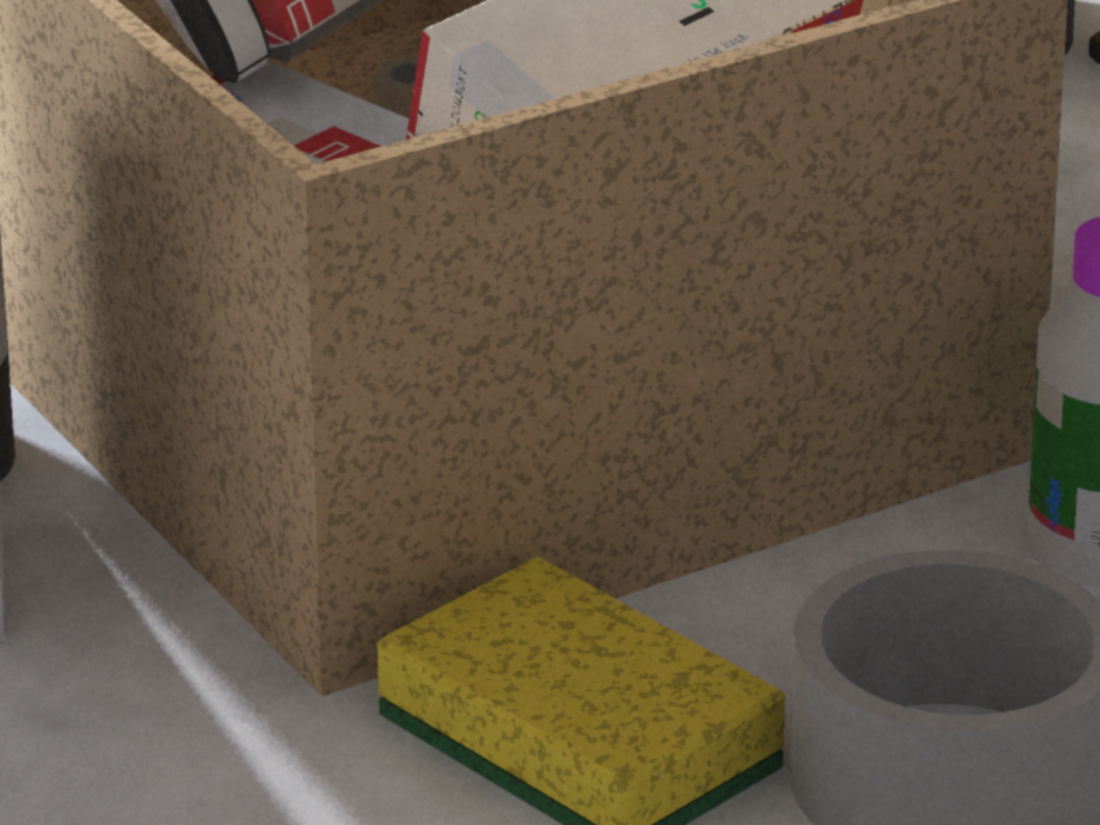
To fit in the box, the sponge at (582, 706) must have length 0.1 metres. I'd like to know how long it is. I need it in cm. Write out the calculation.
Depth ≈ 132.0 cm
Edges: (420, 618), (735, 794)
Size in pixels = √((735 − 420)² + (794 − 618)²) = 361 px
Focal length ≈ 4630 px
Physical size = depth × size in pixels / focal length = 132.0 × 361 / 4630 = 10.3 cm
